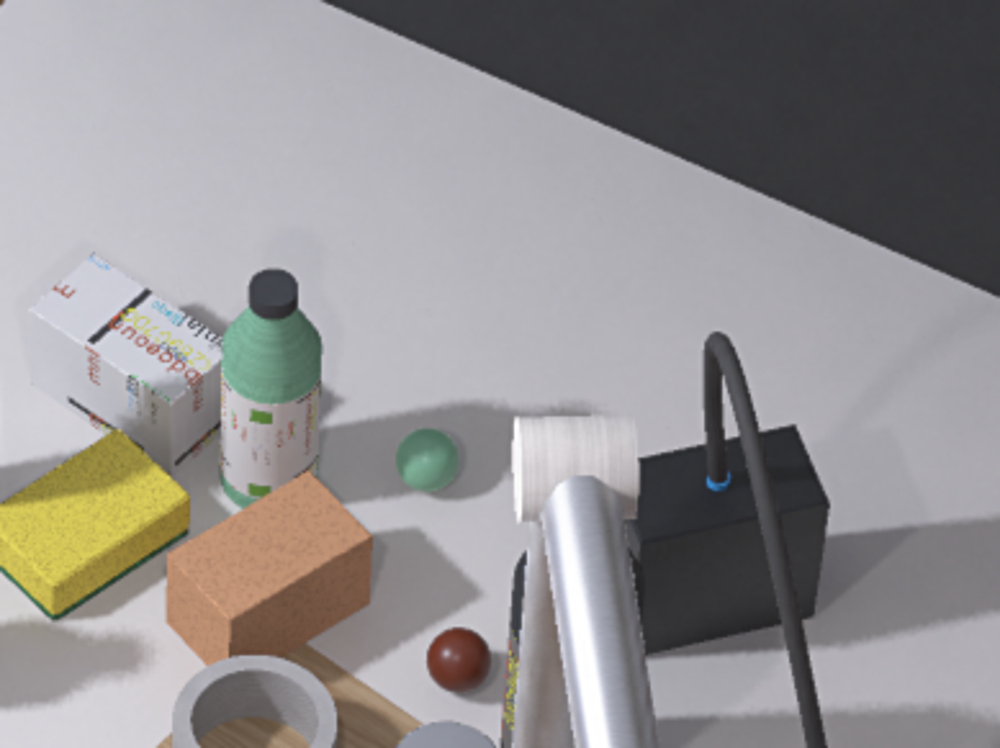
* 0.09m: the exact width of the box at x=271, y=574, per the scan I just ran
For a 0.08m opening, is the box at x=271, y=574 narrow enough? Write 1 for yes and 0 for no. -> 0
